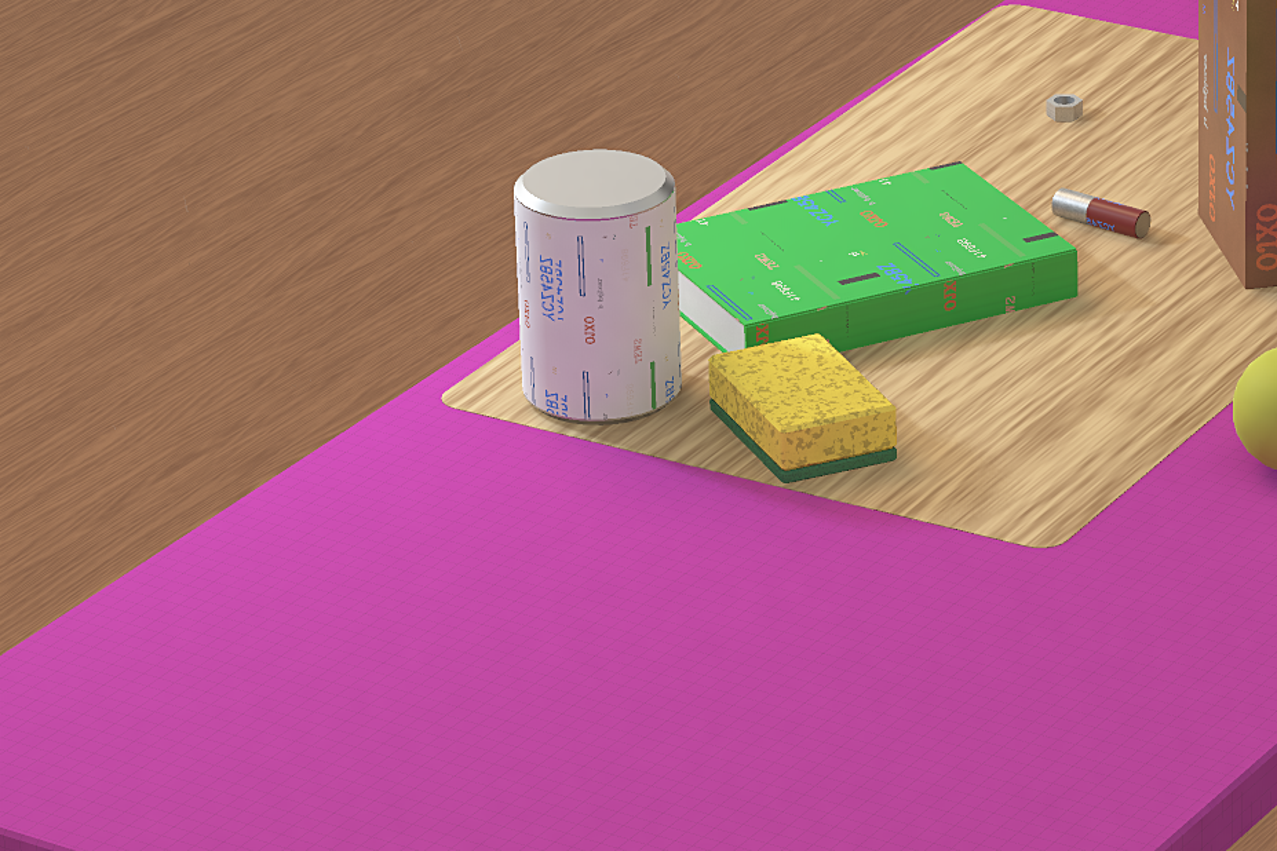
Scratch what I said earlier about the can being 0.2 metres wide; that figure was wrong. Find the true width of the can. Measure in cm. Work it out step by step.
Distance from the camera ≈ 304.0 cm
Opposite edges: (518, 290), (678, 284)
Size in pixels = √((678 - 518)² + (290 - 284)²) = 160 px
Focal length ≈ 6620 px
Actual size = distance from the camera · size in pixels / focal length = 304.0 · 160 / 6620 = 7.3 cm
